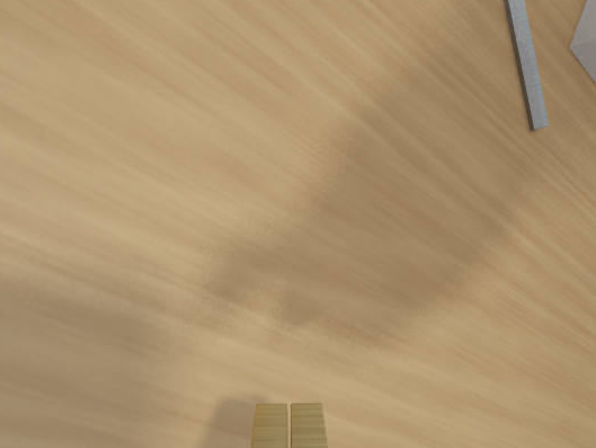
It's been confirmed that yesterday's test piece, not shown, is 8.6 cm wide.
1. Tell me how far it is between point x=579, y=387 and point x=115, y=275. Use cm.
23.5 cm.
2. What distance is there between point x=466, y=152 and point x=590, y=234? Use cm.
10.2 cm.
